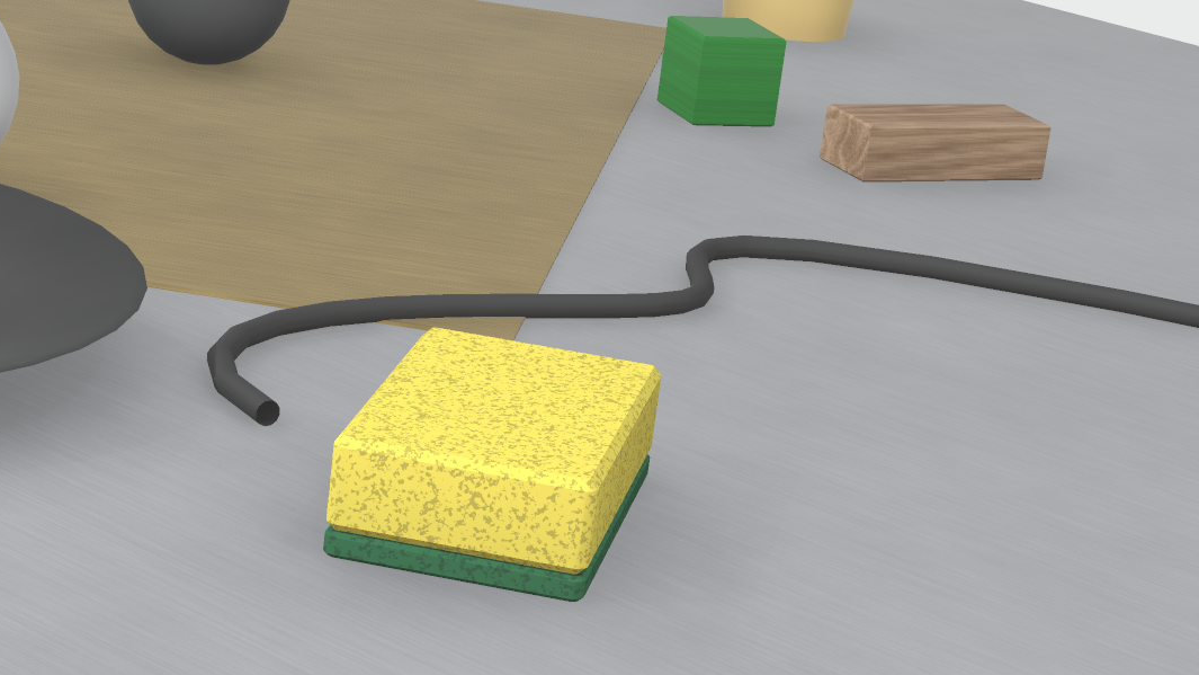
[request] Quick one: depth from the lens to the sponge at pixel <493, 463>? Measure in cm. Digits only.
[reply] 68.1
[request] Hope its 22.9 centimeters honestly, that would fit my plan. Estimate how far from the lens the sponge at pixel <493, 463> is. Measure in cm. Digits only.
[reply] 68.1
